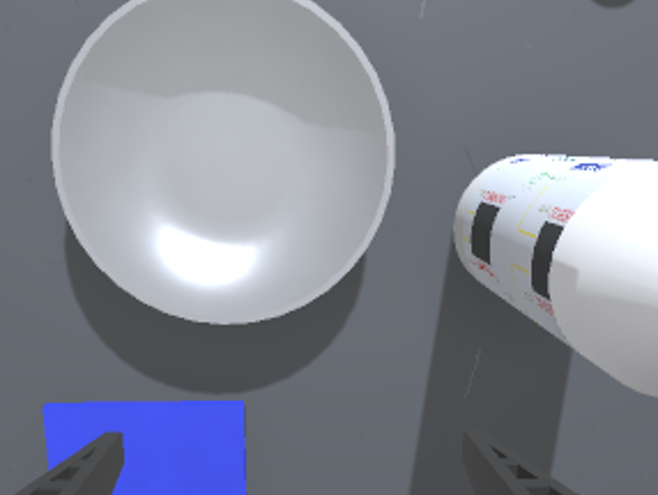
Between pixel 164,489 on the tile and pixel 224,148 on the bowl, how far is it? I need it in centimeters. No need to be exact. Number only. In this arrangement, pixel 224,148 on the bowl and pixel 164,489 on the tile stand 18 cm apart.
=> 18
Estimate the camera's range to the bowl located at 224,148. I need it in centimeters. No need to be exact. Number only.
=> 29
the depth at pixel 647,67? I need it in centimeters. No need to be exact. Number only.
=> 30
